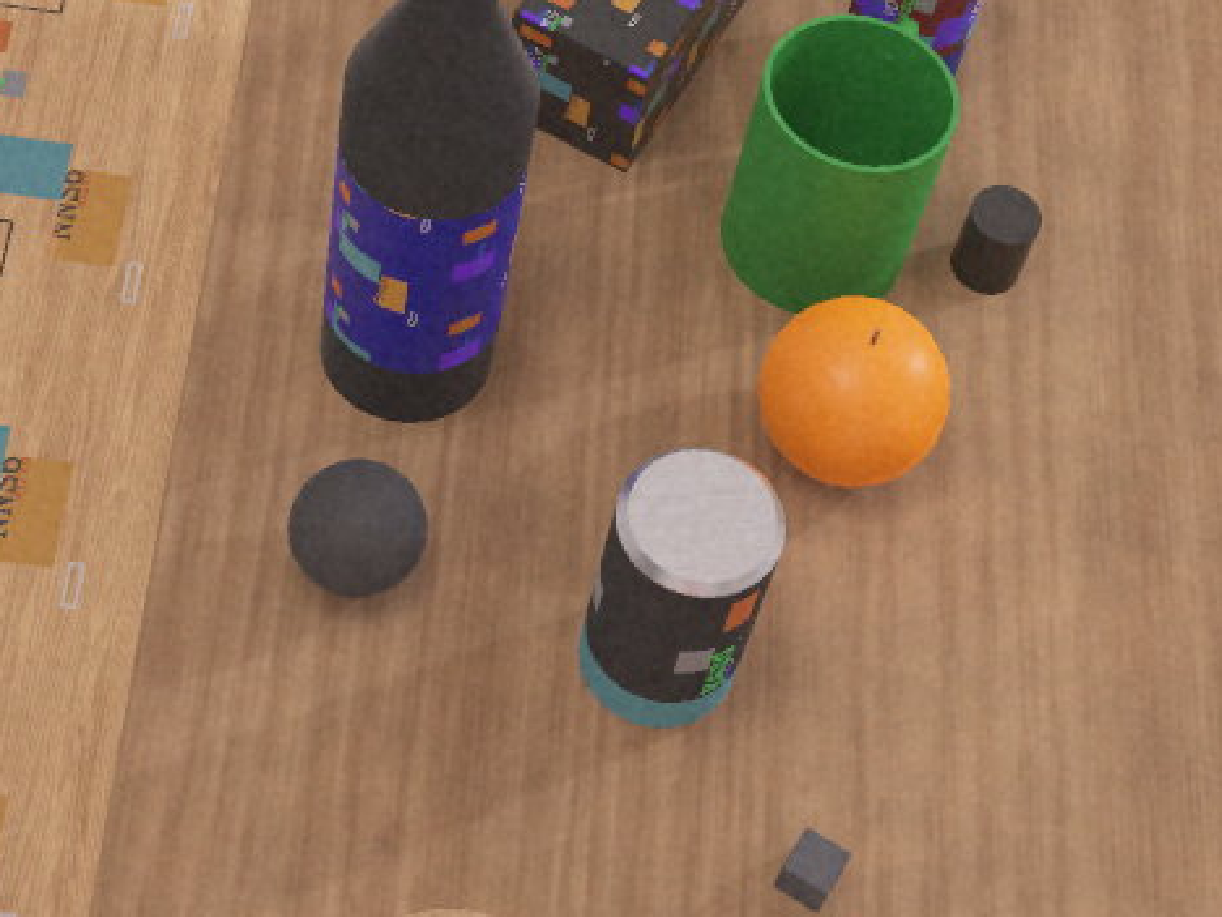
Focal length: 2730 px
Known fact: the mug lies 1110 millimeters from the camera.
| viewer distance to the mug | 1110 millimeters |
